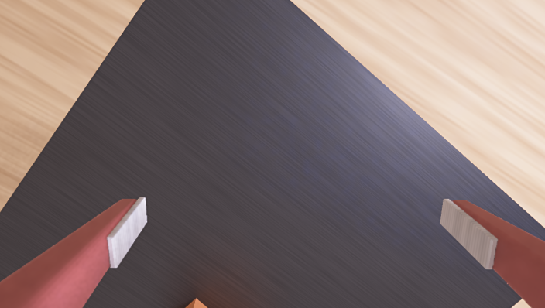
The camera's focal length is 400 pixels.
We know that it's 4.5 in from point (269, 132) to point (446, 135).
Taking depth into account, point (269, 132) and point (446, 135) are 4.5 in apart.
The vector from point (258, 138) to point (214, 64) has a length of 2.1 in.
